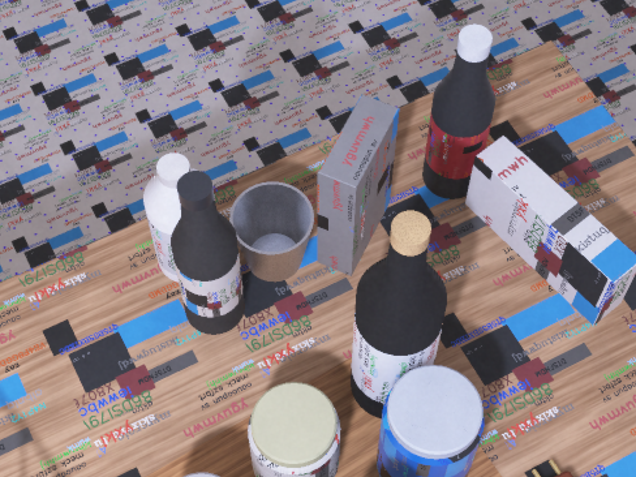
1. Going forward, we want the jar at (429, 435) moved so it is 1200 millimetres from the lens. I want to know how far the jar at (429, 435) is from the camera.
Roughly 986 millimetres.
